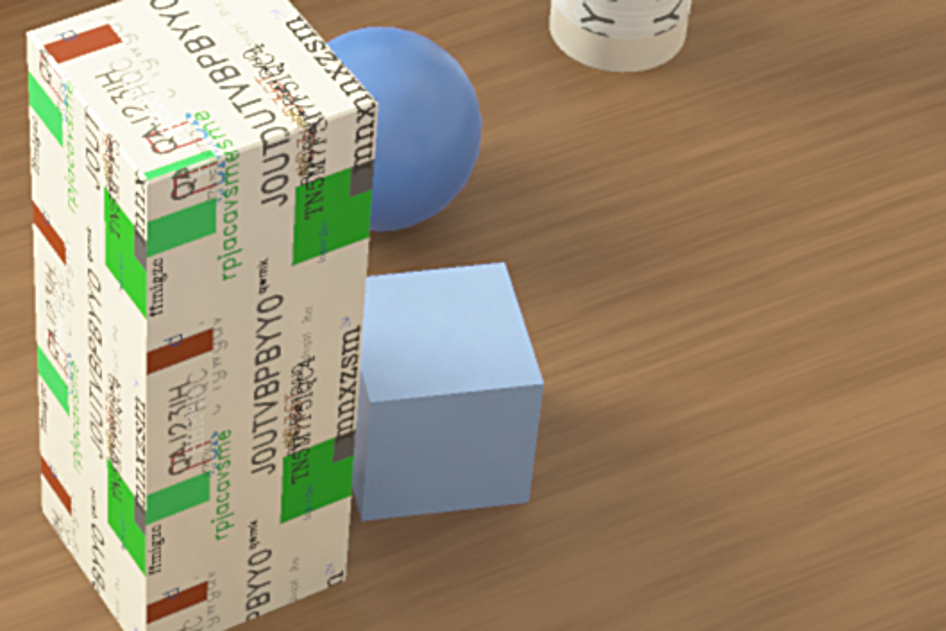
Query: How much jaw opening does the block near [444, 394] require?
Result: Around 5.5 centimeters.
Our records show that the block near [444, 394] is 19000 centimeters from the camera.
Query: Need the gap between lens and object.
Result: About 97.2 centimeters, going by the photo. Is 19000 centimeters a typo?
